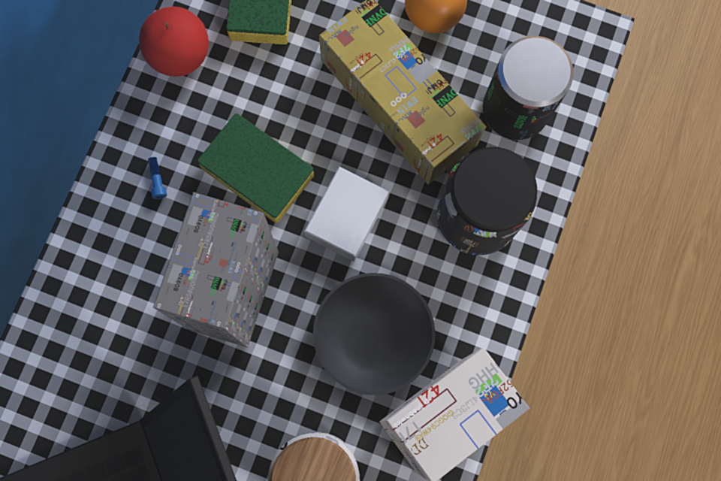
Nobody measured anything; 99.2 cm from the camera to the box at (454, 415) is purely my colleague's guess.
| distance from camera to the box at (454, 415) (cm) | 73.7 |
